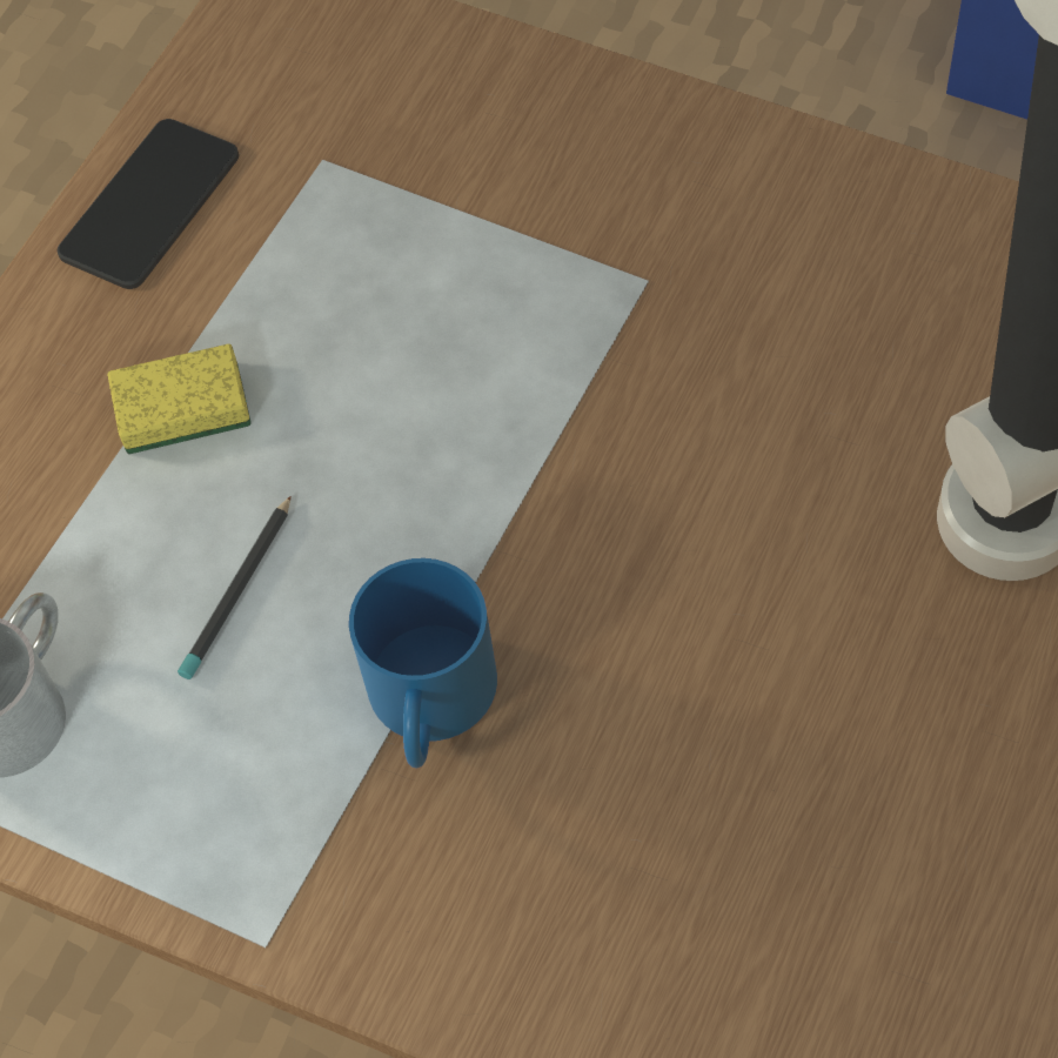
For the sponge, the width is 6 cm.
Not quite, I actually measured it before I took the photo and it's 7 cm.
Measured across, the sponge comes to 7 cm.
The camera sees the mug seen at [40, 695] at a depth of 149 cm.
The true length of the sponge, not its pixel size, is 10 cm.
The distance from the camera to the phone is 178 cm.
